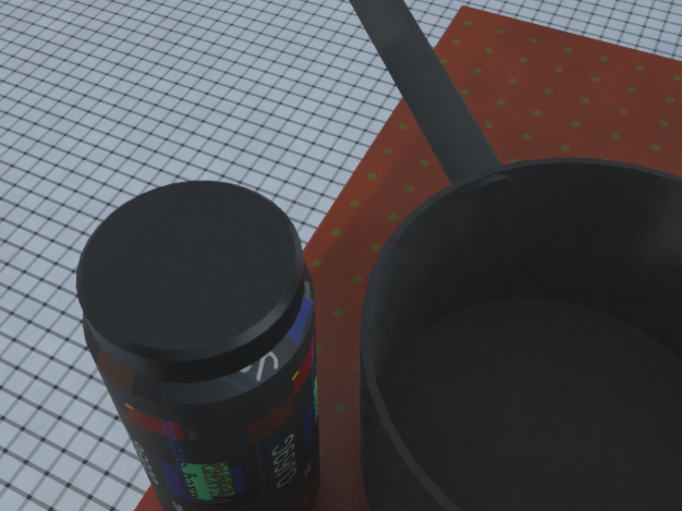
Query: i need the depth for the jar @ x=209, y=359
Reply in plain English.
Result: The jar @ x=209, y=359 sits 19.3 cm from the camera.
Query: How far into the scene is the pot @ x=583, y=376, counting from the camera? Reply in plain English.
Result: The camera sees the pot @ x=583, y=376 at a depth of 35.8 cm.
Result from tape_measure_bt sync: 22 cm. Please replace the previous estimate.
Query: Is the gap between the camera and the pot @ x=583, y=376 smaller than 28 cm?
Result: yep
